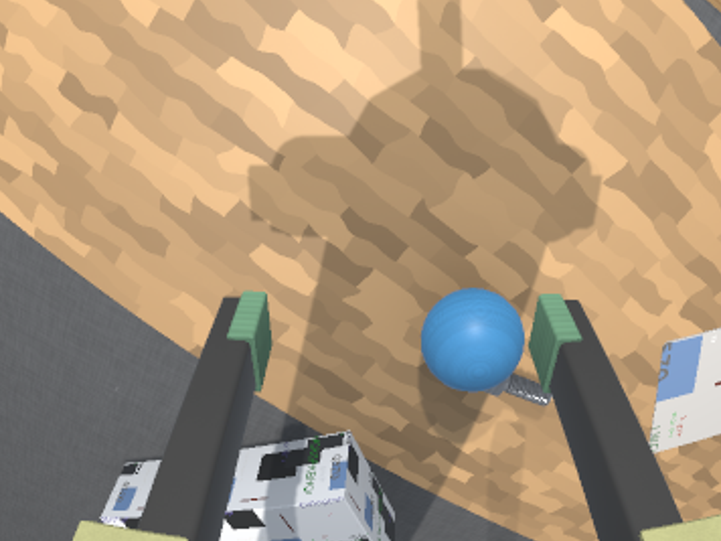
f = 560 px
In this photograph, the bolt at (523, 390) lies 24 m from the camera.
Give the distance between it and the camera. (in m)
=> 24 m can't be right. It looks like about 0.252 m.
